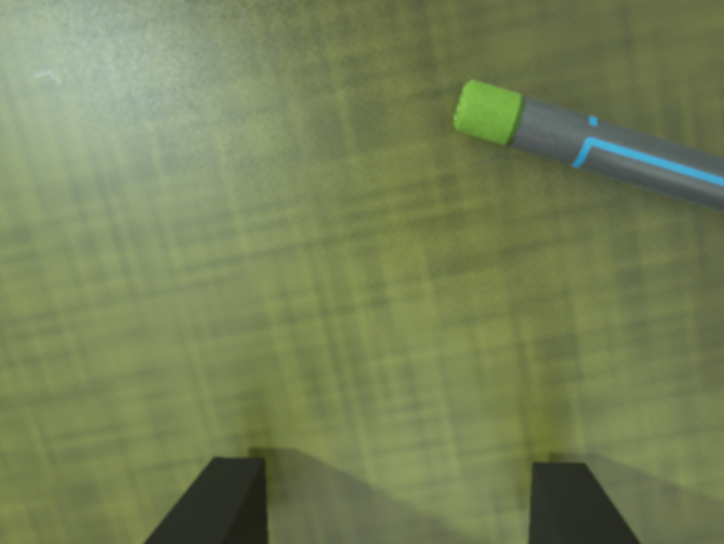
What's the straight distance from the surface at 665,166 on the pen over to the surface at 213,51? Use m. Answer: 0.079 m
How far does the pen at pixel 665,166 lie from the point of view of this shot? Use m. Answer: 0.102 m
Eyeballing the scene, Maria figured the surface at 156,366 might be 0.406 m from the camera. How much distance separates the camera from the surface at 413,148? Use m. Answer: 0.114 m
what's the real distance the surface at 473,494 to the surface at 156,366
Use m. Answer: 0.068 m
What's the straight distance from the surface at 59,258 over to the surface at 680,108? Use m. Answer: 0.116 m
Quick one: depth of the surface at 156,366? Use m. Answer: 0.128 m
